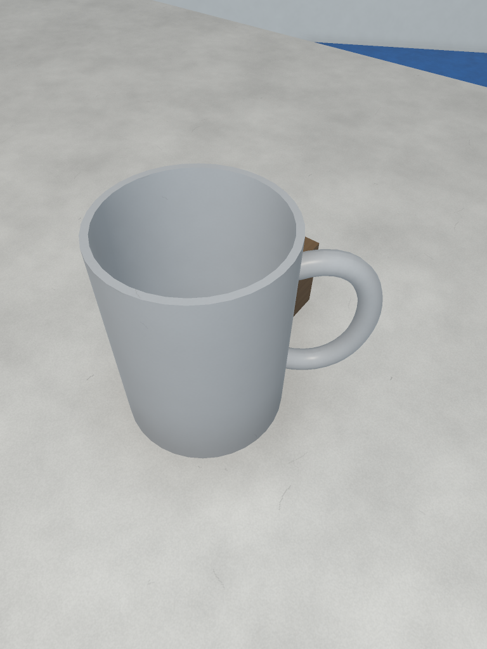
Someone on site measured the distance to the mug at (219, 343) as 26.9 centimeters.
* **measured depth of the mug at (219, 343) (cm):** 26.9
